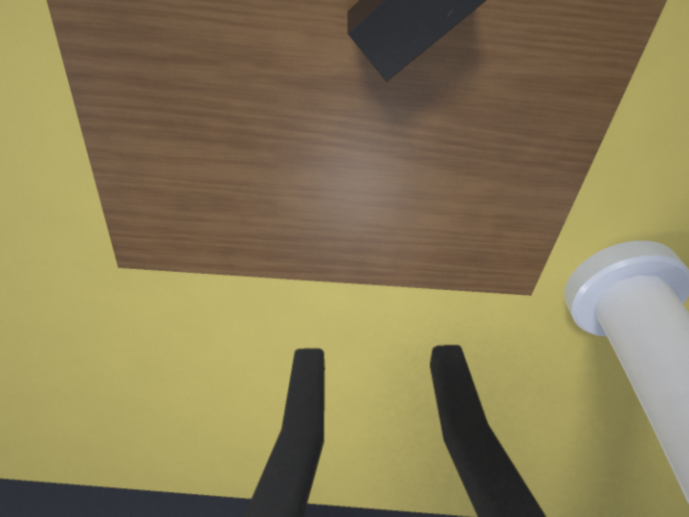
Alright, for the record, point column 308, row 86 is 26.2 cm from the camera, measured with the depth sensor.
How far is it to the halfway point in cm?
13.1 cm
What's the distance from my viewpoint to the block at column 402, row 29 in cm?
20.8 cm
